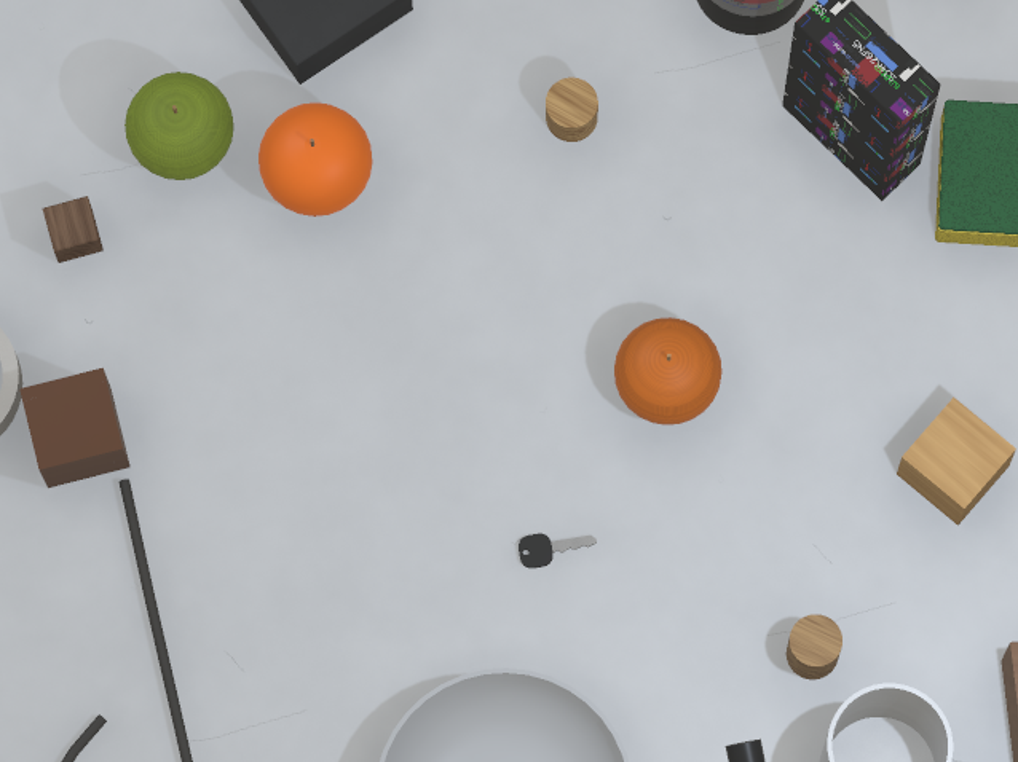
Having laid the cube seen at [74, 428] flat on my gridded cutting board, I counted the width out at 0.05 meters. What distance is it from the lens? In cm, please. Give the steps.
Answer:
Physical span = 5.0 cm, as given
Endpoints: (32, 438), (116, 417)
Span in pixels = sqrt((116 - 32)^2 + (438 - 417)^2) = 87 px
Focal length ≈ 4870 px
Distance from the camera = focal length * physical span / span in pixels = 4870 * 5.0 / 87 = 279.9 cm
